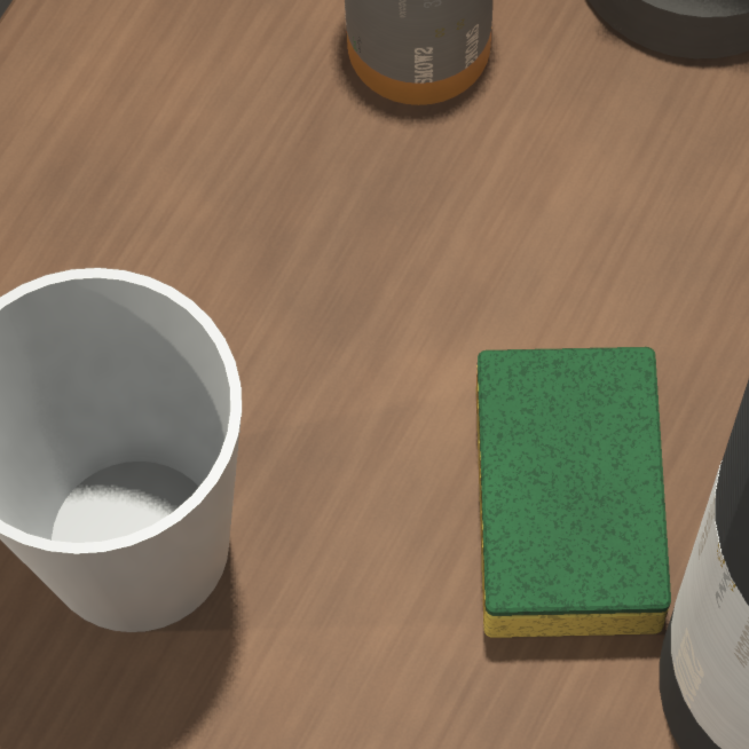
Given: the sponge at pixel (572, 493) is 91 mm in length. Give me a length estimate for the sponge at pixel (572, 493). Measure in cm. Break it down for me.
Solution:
Actual span ≈ 9.1 cm (from the question)
There's nothing to calculate: the length is 9.1 cm.
